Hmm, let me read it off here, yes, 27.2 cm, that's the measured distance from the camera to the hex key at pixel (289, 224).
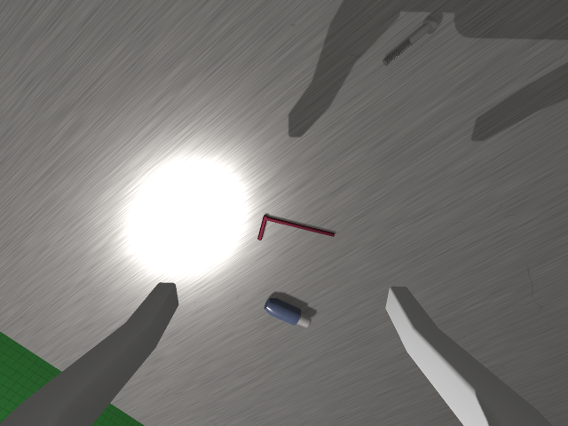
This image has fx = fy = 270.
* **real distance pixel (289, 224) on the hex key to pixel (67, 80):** 22.6 cm
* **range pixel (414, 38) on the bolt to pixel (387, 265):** 20.9 cm
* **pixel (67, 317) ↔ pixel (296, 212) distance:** 30.8 cm
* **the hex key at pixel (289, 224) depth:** 27.2 cm
